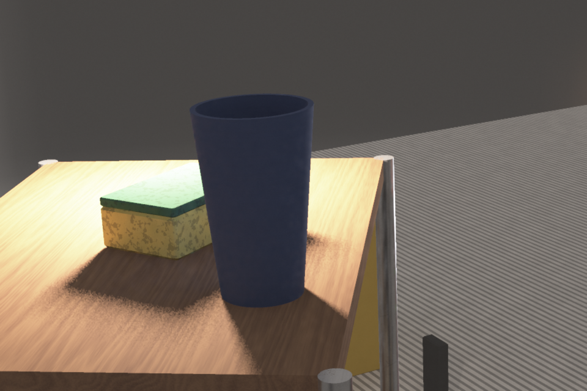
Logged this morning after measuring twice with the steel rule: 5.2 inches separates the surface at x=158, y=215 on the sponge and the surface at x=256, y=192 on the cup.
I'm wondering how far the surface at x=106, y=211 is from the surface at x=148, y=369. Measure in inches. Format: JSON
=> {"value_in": 8.2}
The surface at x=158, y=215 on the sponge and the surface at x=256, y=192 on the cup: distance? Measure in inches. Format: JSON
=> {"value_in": 5.2}
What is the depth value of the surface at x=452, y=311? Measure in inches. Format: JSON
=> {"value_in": 168.1}
